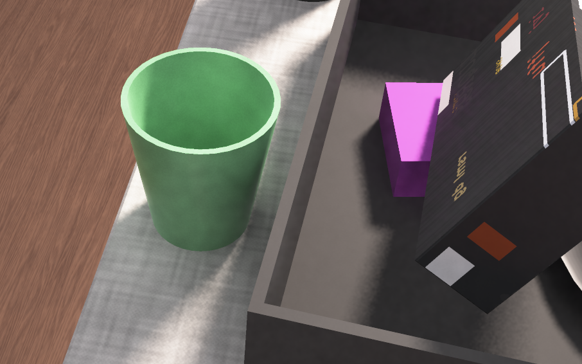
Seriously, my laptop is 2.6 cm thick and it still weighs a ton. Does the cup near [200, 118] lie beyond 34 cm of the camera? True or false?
true
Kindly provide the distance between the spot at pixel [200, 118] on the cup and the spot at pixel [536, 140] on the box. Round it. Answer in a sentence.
That's roughly 19 cm.
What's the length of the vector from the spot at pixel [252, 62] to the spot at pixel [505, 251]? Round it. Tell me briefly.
approx 16 cm
